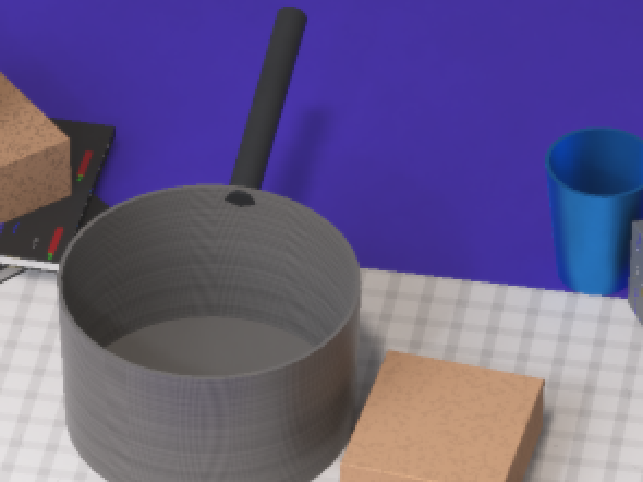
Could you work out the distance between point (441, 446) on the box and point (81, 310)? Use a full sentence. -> The vector from point (441, 446) on the box to point (81, 310) has a length of 0.27 m.
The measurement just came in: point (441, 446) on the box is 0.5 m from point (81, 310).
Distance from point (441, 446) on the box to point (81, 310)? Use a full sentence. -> The direct distance between point (441, 446) on the box and point (81, 310) works out to 0.5 m.
